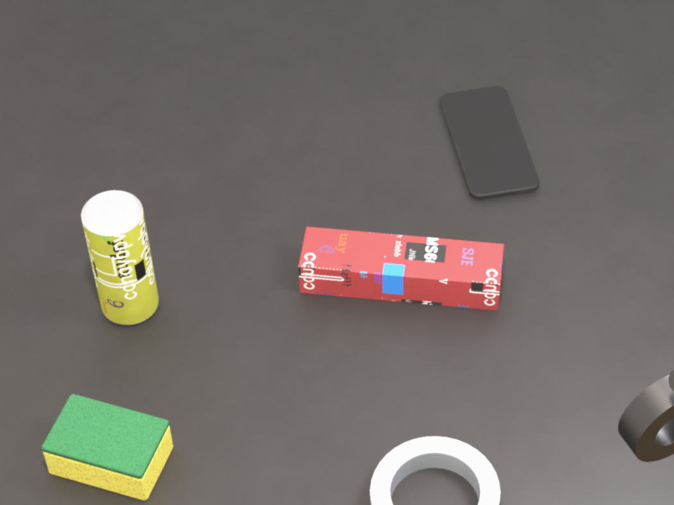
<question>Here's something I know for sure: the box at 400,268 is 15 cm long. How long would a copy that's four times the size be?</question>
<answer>60 cm.</answer>
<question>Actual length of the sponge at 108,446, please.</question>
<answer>~8 cm.</answer>
